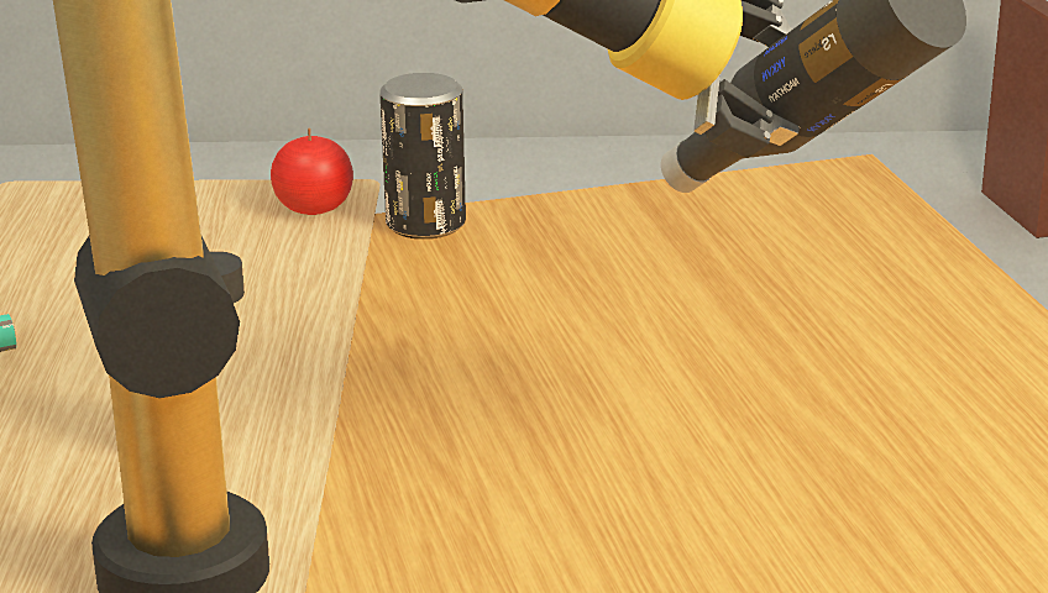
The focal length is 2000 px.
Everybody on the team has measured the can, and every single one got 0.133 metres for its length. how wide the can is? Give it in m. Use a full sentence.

For the can, the width is 0.064 metres.

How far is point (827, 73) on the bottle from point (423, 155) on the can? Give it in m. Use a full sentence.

Measured point to point, point (827, 73) on the bottle and point (423, 155) on the can are 0.52 metres apart.

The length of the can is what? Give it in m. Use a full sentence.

The true length of the can, not its pixel size, is 0.133 metres.

